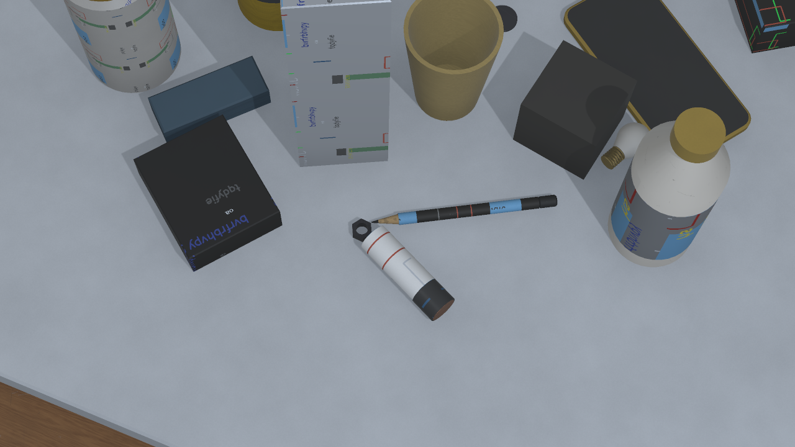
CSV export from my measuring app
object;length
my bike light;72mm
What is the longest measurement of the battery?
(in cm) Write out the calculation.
Depth ≈ 92.8 cm
Endpoints: (369, 234), (445, 312)
Size in pixels = √((445 - 369)² + (312 - 234)²) = 109 px
Focal length ≈ 1410 px
Actual size = depth × size in pixels / focal length = 92.8 × 109 / 1410 = 7.2 cm
